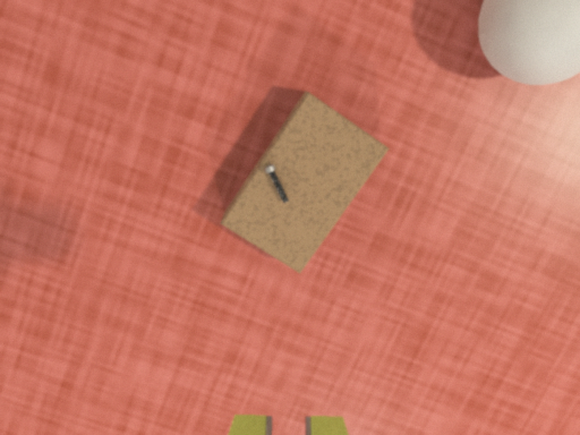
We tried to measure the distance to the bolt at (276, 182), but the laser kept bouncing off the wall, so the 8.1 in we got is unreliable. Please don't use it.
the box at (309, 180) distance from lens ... 9.3 in
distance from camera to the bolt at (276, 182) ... 9.2 in
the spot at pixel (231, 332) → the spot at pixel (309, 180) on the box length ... 3.6 in
